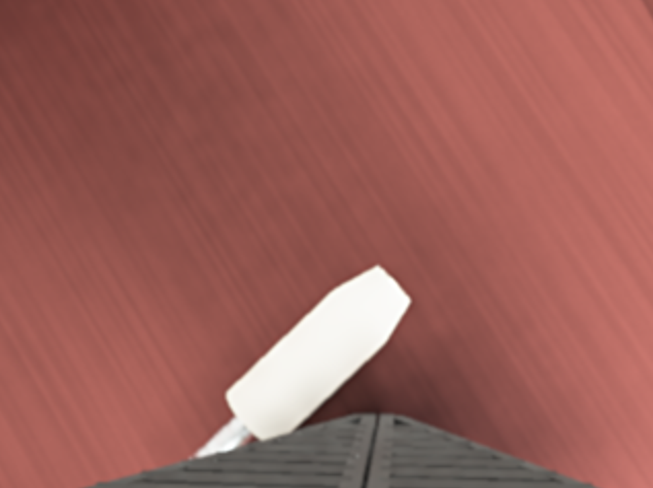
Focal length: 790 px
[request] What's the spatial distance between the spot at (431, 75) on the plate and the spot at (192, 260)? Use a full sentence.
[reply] The Euclidean distance from the spot at (431, 75) on the plate to the spot at (192, 260) measures 4.7 centimeters.
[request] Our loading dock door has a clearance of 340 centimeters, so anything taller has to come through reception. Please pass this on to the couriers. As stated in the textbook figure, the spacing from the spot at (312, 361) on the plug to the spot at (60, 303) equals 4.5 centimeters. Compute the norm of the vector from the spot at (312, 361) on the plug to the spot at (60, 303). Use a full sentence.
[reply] The straight-line distance between the spot at (312, 361) on the plug and the spot at (60, 303) is 4.5 centimeters.
